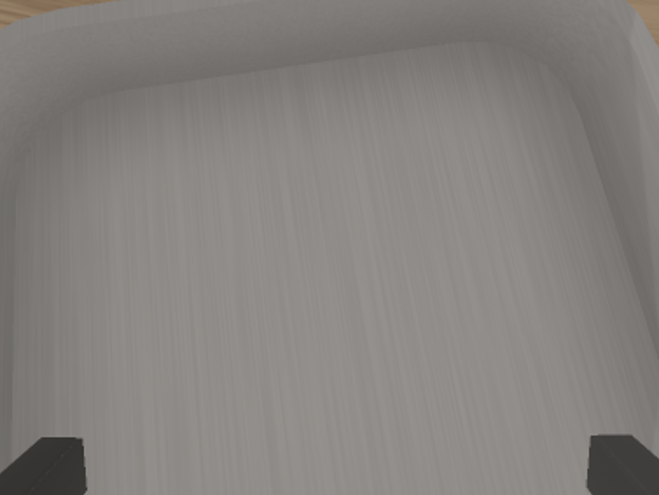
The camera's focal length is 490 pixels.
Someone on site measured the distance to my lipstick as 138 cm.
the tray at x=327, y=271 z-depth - 17.6 cm.
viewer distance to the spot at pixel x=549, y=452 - 16.1 cm.
